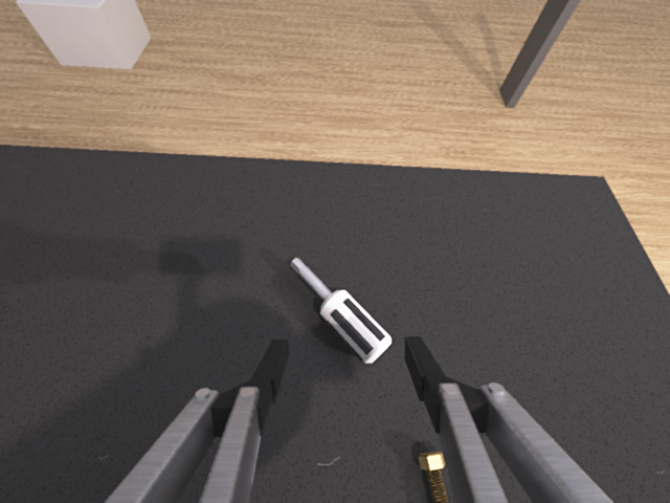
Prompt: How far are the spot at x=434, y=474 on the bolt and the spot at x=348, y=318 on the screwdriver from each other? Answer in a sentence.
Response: The vector from the spot at x=434, y=474 on the bolt to the spot at x=348, y=318 on the screwdriver has a length of 0.097 m.

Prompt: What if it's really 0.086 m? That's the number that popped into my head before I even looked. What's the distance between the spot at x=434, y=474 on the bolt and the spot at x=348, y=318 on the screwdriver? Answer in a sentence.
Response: The distance from the spot at x=434, y=474 on the bolt to the spot at x=348, y=318 on the screwdriver is 0.097 m.

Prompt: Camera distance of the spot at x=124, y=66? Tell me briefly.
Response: The spot at x=124, y=66 is at a depth of 1.485 m.

